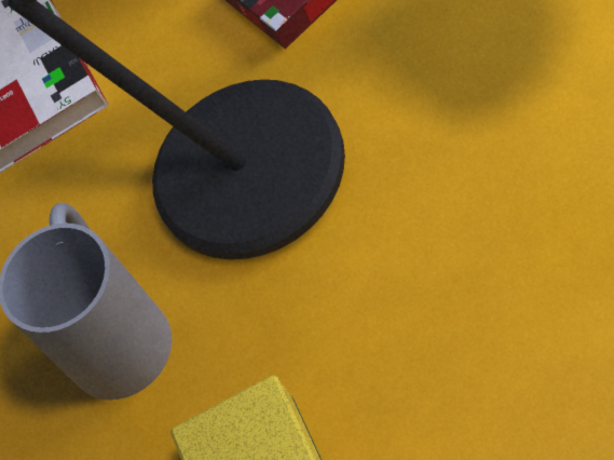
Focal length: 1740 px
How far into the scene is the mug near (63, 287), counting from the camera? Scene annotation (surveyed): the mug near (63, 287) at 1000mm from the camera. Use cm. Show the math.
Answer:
Depth ≈ 100.0 cm (as stated)
Answer: 100.0 cm
